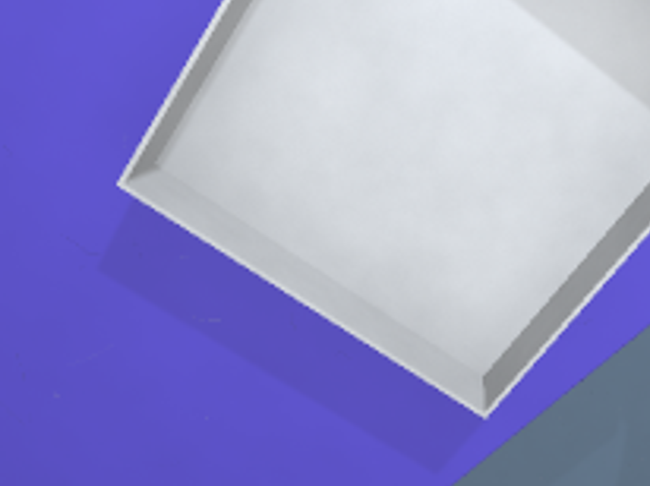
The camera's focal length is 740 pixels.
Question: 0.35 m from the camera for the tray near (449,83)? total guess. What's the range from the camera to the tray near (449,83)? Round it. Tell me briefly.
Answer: Measured from the camera, the tray near (449,83) is 0.36 m away.

